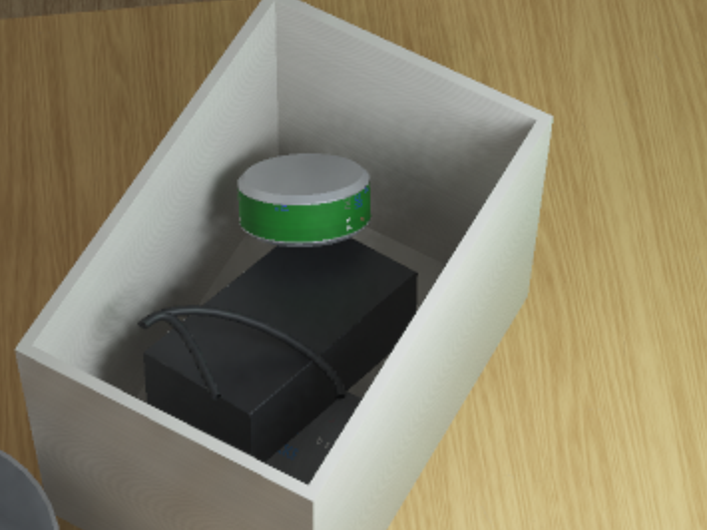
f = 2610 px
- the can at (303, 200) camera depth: 164 cm.
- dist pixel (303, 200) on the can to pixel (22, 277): 26 cm.
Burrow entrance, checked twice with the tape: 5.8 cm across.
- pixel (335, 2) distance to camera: 192 cm.
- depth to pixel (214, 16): 191 cm.
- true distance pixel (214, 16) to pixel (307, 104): 21 cm.
